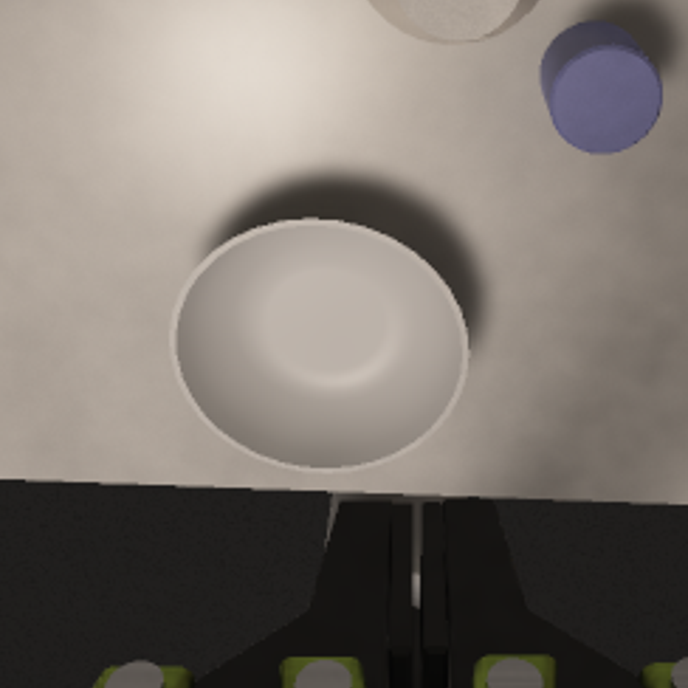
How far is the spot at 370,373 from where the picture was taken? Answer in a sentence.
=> It's roughly 0.482 m from the lens.
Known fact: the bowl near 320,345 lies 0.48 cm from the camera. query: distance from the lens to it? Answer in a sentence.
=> 0.48 cm can't be right. It looks like about 0.476 m.
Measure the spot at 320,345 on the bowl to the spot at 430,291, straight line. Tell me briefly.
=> Around 0.068 m, point to point.
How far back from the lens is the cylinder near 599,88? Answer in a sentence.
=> The cylinder near 599,88 sits about 0.359 m away.
